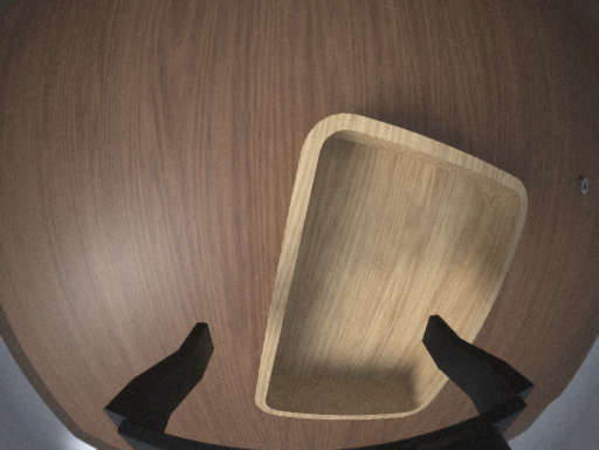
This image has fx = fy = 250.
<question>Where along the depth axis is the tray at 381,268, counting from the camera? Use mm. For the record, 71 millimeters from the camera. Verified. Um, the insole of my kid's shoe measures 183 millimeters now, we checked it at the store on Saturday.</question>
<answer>71 millimeters</answer>
